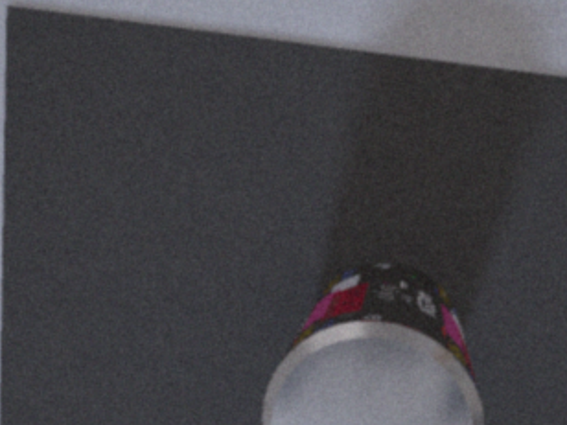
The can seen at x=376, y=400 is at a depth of 18.9 cm.
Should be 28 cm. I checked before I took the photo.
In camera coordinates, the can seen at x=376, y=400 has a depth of 28 cm.
